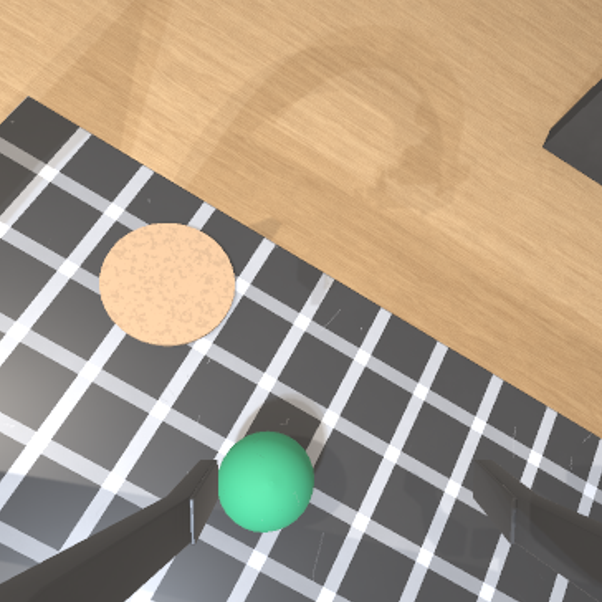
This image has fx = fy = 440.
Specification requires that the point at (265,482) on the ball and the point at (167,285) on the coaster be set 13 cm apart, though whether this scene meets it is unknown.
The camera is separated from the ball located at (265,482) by 26 cm.
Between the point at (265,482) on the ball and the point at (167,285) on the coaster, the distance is 18 cm.
